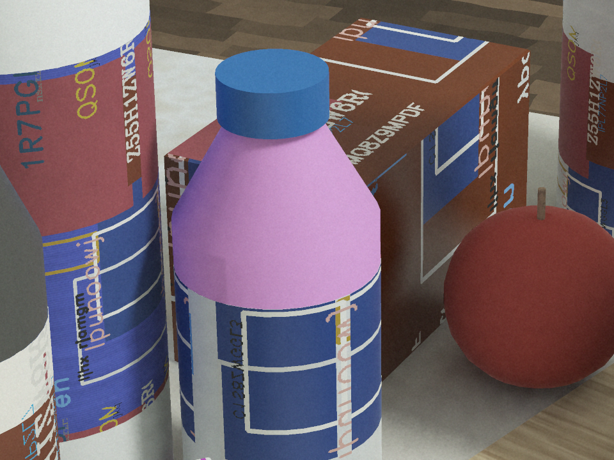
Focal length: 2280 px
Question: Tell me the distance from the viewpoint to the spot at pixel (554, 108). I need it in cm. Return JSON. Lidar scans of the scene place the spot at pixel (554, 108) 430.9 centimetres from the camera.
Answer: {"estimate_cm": 430.9}

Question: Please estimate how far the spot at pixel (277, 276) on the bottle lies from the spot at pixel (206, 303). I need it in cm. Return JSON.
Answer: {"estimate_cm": 3.3}

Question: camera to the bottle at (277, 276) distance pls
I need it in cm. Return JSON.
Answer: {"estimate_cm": 81.9}

